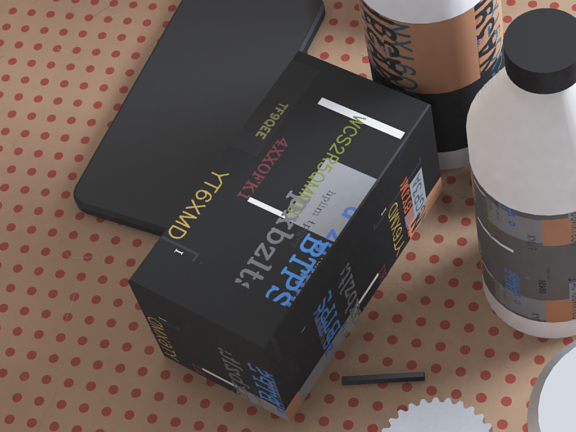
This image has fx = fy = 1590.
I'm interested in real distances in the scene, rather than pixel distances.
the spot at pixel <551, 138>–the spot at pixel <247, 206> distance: 5.9 inches
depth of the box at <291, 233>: 26.5 inches
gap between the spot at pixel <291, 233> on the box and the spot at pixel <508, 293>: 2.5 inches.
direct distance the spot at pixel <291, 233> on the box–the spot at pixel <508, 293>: 2.5 inches
